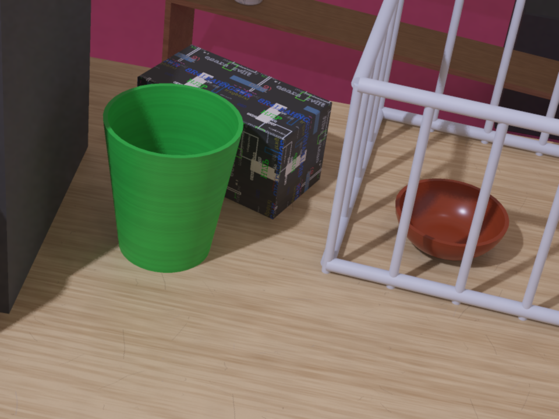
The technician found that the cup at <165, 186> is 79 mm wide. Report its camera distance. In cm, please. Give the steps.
True span = 7.9 cm (as stated)
Endpoints: (111, 184), (231, 169)
Apparent span = sqrt((231 - 111)^2 + (184 - 169)^2) = 121 px
Focal length: about 1170 px
Distance from the camera = focal length * true span / apparent span = 1170 * 7.9 / 121 = 76.4 cm
